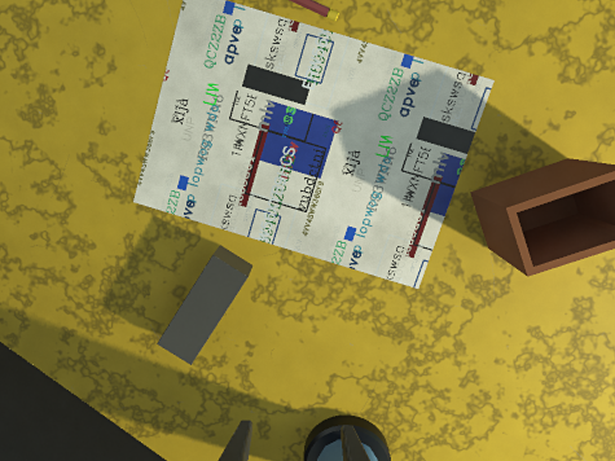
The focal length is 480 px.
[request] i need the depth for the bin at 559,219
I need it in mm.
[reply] roughly 468 mm
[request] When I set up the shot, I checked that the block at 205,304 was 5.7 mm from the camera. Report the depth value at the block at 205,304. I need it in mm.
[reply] About 455 mm, going by the photo. Is 5.7 mm a typo?
